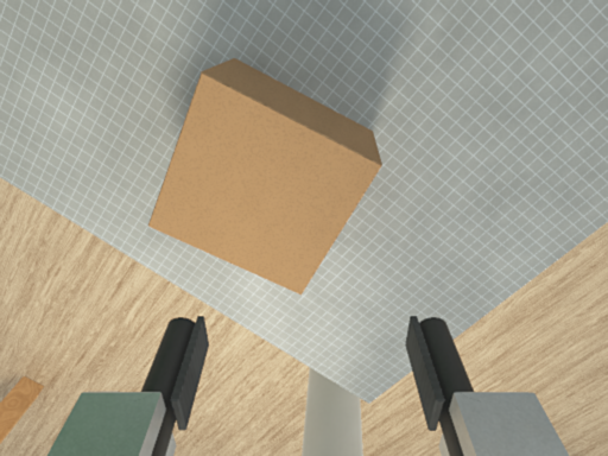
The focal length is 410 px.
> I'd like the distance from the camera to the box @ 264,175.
25 centimeters
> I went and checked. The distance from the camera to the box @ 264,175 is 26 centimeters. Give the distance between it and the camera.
26 centimeters
